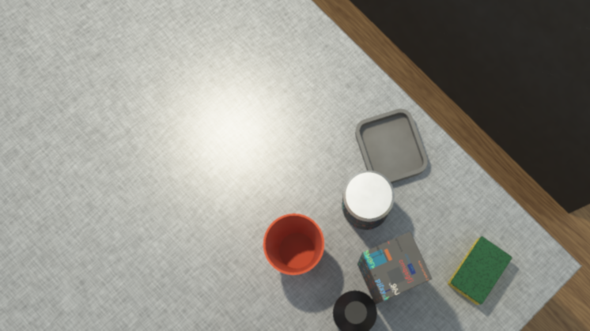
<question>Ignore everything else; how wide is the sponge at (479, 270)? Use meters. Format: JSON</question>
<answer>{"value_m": 0.057}</answer>
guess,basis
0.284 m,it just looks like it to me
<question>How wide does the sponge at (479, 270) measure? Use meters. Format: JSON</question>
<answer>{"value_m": 0.057}</answer>
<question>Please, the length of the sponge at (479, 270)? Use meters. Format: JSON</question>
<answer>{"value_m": 0.089}</answer>
